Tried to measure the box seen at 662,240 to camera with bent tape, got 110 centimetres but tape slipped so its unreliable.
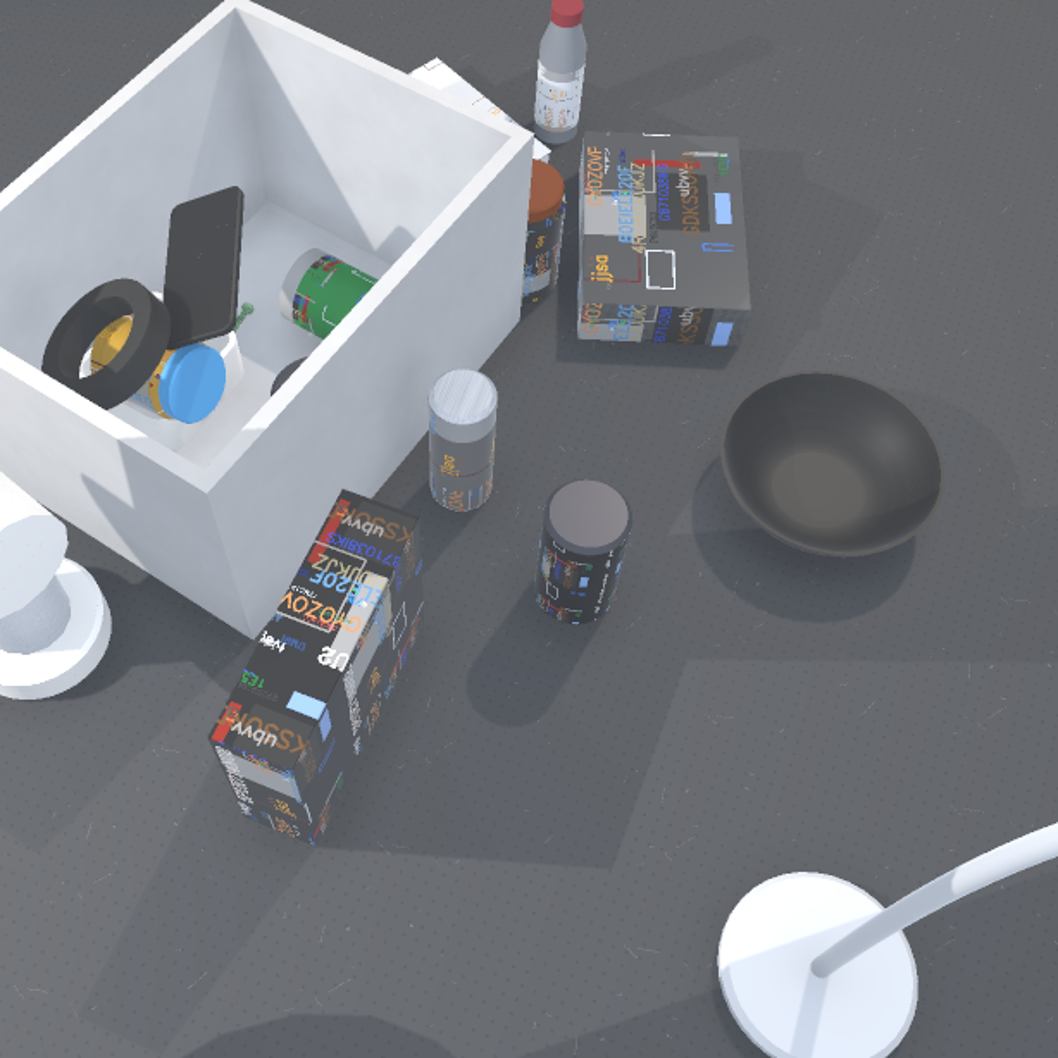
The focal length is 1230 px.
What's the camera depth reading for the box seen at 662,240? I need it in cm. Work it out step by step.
Real size ~ 15.2 cm
Edges: (579, 237), (744, 239)
Size in pixels = sqrt((744 - 579)**2 + (239 - 237)**2) = 165 px
Distance = focal length * real size / size in pixels = 1230 * 15.2 / 165 = 113.3 cm
